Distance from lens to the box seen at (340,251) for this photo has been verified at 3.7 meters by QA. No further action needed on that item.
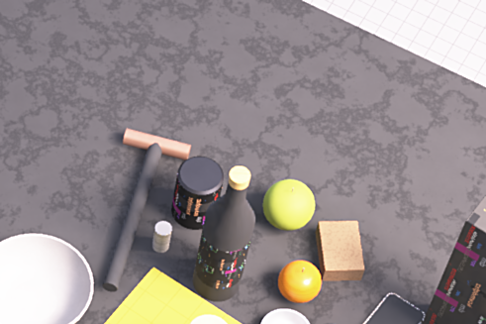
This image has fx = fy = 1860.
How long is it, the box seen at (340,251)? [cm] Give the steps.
Depth = 370.0 cm (given)
Edges: (335, 221), (343, 280)
Span in pixels = √((343 - 335)² + (280 - 221)²) = 60 px
True span = depth × span in pixels / focal length = 370.0 × 60 / 1860 = 11.9 cm
